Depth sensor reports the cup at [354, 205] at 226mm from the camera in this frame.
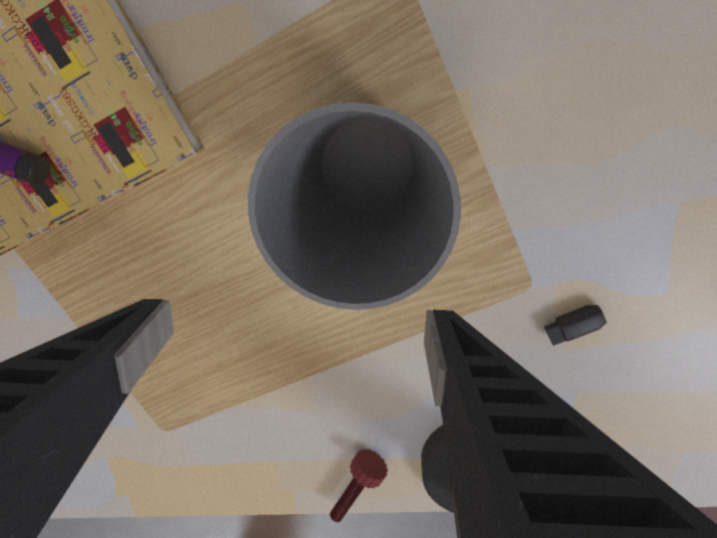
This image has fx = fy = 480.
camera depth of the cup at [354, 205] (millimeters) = 226
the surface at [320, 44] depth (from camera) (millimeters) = 202
